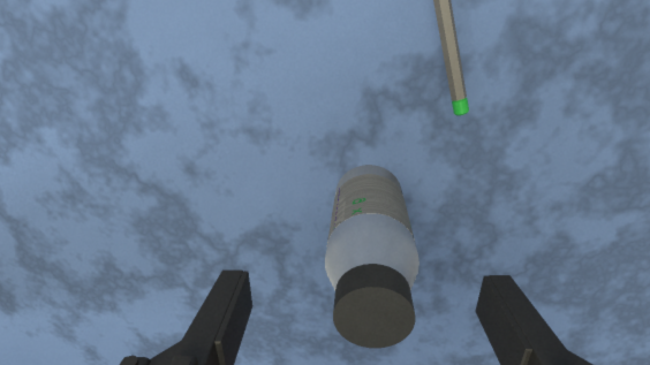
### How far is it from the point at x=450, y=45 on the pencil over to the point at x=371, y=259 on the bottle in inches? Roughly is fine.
5 inches

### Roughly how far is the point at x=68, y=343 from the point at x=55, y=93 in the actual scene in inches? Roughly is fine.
9 inches

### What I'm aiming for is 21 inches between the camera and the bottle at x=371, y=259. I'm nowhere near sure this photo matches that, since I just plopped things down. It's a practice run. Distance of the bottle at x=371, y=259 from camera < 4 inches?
no

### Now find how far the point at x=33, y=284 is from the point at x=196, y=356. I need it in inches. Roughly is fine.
10 inches

